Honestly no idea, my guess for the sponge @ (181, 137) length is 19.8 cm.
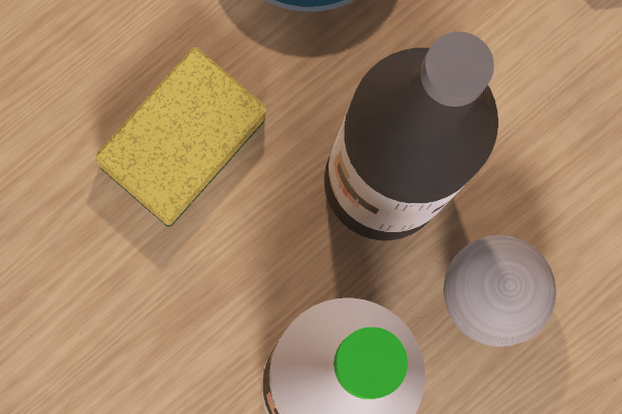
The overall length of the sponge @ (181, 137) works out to 9.5 cm.
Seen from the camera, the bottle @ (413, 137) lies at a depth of 73.7 cm.
